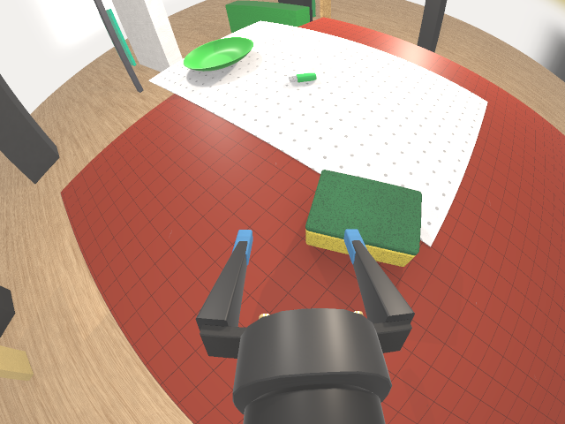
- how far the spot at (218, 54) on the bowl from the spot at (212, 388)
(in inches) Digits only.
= 21.4
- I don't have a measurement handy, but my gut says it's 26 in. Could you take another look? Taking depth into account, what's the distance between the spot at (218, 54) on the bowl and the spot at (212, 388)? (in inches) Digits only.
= 21.4
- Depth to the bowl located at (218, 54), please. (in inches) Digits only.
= 17.5
